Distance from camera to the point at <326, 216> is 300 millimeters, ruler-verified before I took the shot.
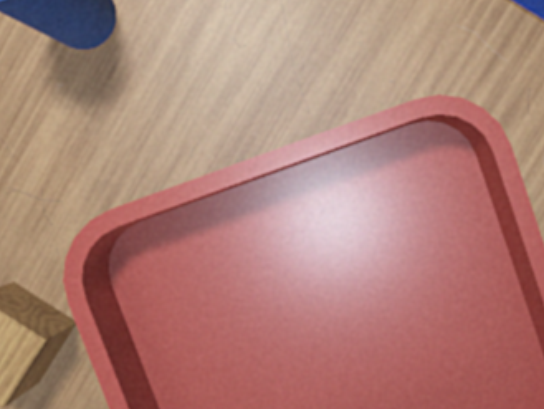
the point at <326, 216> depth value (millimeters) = 300
